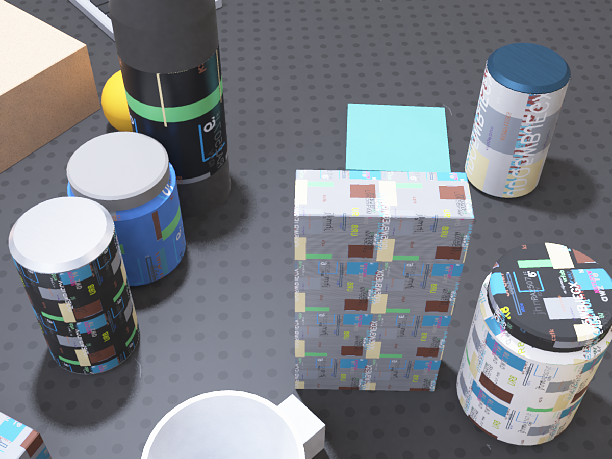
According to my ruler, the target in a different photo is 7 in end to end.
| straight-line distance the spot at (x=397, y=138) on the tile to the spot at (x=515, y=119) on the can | 5.5 in |
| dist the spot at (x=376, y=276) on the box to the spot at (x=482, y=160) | 9.8 in |
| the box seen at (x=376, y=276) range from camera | 18.7 in |
